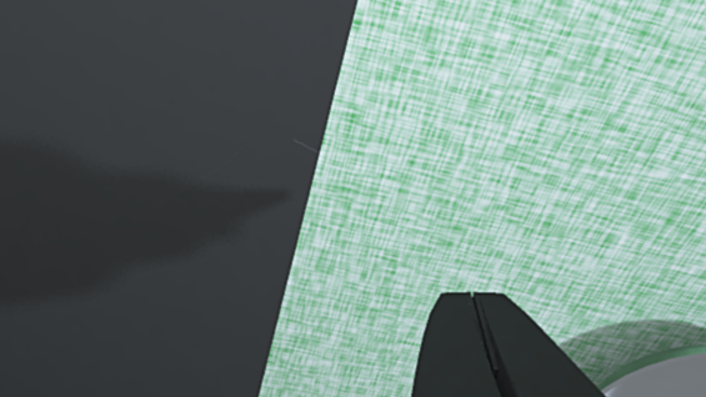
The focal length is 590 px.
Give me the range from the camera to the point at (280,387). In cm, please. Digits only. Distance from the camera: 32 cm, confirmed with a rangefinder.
32

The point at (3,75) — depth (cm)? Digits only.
22.5

